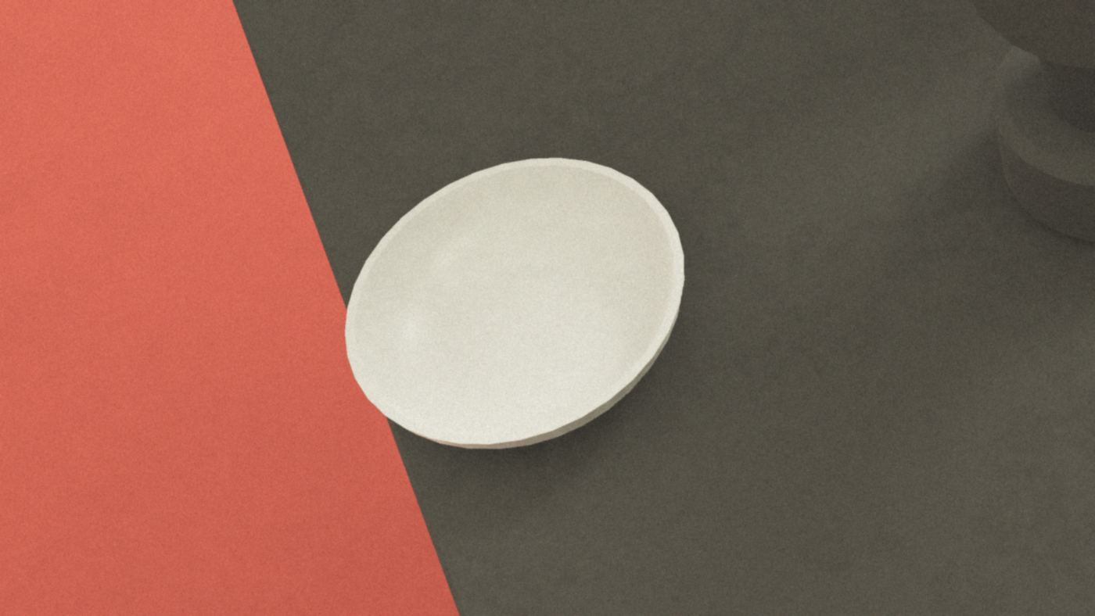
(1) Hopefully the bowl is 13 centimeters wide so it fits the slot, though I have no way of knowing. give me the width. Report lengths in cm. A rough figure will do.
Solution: It measures about 11 centimeters.
